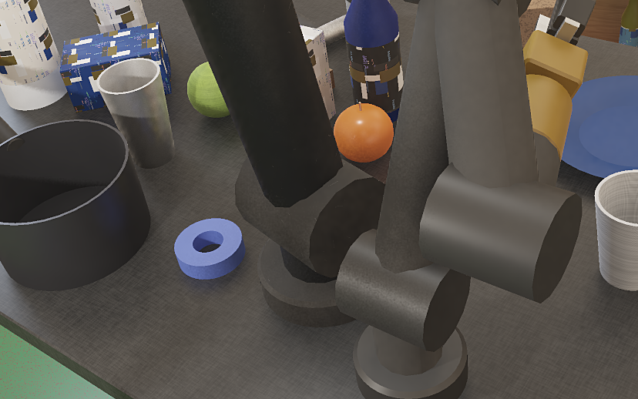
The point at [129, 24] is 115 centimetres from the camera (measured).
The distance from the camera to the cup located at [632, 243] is 69 centimetres.
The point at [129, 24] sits 115 centimetres from the camera.
